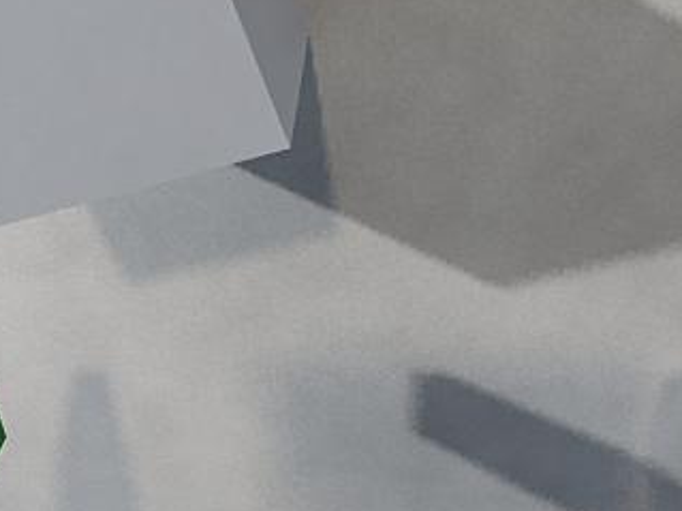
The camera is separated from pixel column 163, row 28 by 8.3 centimeters.
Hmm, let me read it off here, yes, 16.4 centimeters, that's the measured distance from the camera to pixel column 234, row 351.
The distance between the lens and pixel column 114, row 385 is 17 centimeters.
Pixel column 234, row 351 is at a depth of 16.4 centimeters.
